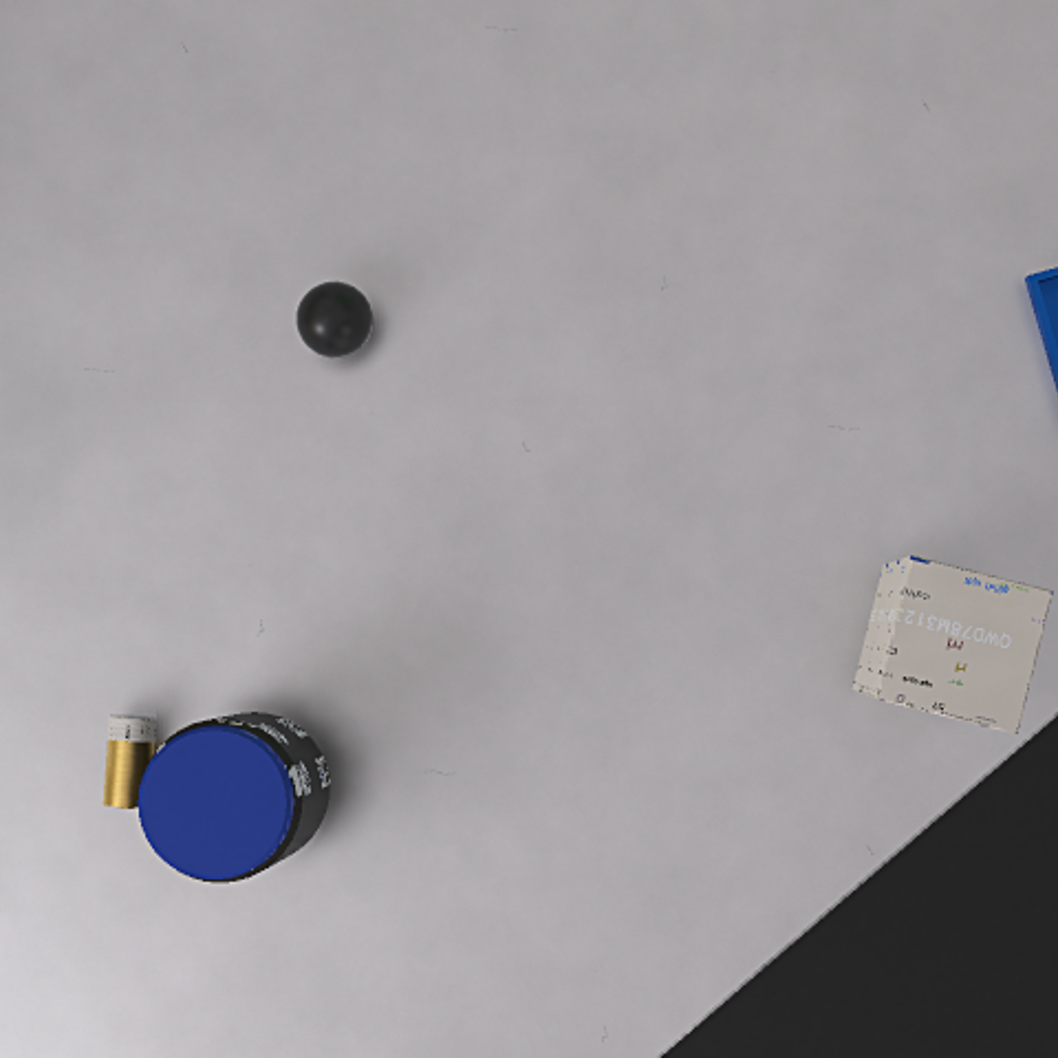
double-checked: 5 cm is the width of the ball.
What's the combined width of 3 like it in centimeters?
15
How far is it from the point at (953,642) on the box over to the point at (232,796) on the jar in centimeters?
46
